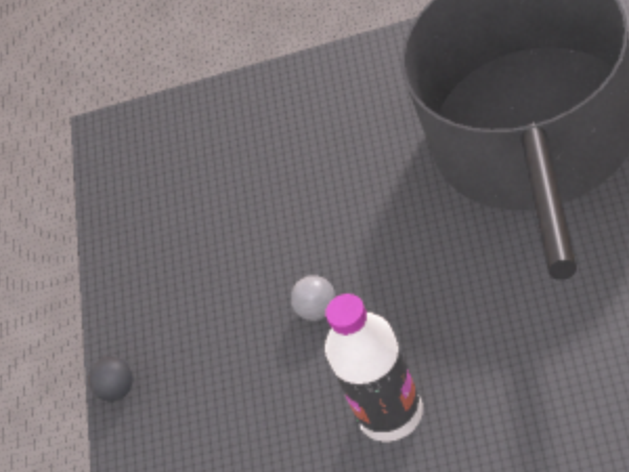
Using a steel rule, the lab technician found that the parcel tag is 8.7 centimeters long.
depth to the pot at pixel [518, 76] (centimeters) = 164
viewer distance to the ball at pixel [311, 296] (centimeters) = 150
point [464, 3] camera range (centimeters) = 159
